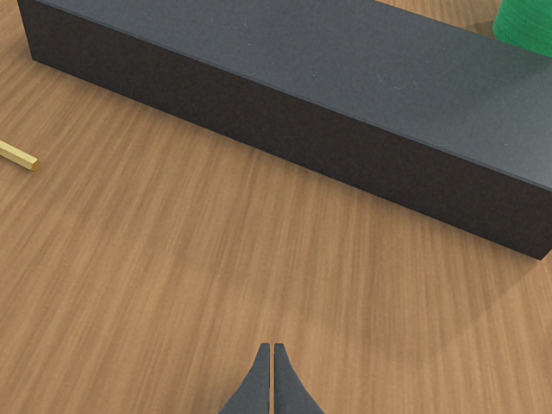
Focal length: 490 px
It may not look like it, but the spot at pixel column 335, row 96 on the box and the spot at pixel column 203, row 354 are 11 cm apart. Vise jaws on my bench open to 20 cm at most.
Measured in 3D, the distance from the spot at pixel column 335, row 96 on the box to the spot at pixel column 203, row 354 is 11 cm.
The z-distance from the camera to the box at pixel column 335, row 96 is 19 cm.
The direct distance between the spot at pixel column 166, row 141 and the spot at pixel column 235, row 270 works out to 7 cm.
